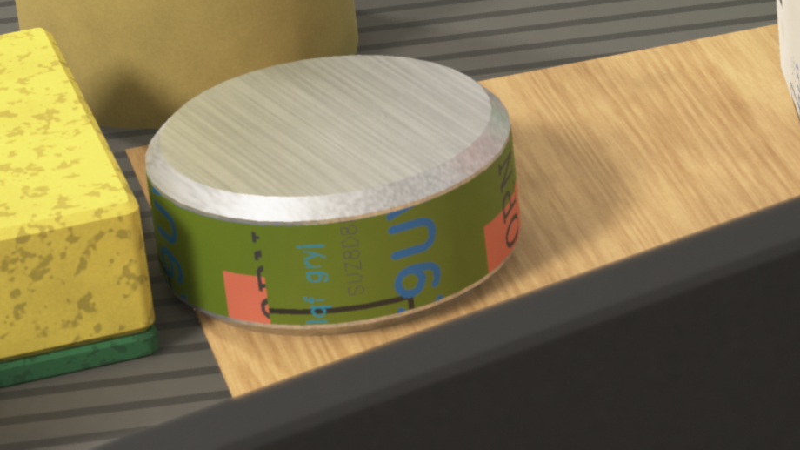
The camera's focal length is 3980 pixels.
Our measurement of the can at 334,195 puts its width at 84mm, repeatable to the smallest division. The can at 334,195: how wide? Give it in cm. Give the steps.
Real span: about 8.4 cm (given)
So the width is 8.4 cm.
